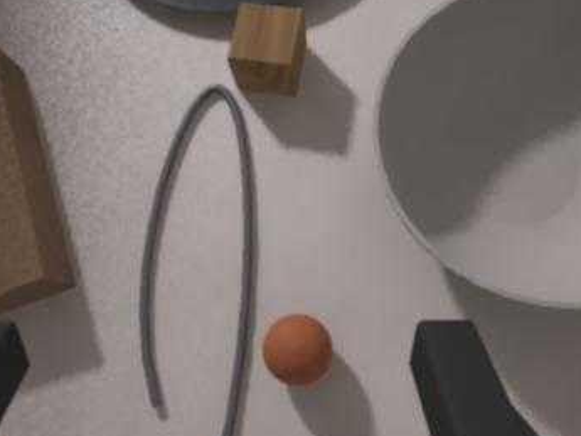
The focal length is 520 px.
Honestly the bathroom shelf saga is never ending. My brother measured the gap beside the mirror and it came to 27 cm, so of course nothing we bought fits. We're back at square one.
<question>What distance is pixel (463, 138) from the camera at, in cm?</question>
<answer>Close to 36.2 cm.</answer>
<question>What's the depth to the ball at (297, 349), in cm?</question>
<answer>The depth is 29.8 cm.</answer>
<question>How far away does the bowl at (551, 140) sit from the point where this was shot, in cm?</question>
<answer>Estimated at 35.7 cm.</answer>
